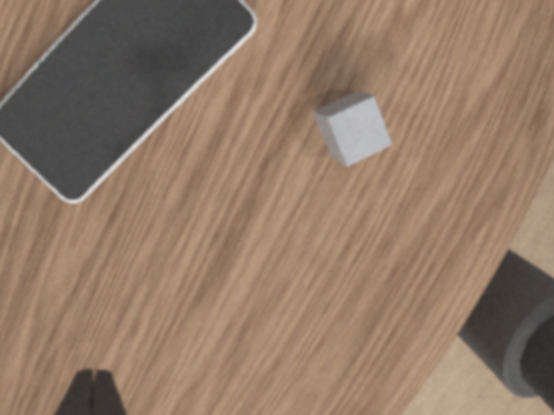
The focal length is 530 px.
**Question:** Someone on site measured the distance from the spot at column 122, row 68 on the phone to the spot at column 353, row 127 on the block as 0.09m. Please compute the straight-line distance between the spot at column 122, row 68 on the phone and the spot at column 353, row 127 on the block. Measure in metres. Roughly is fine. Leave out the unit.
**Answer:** 0.09

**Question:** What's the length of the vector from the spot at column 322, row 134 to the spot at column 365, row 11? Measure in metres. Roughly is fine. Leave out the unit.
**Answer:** 0.05

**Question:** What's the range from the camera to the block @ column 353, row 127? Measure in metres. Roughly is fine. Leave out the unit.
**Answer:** 0.2

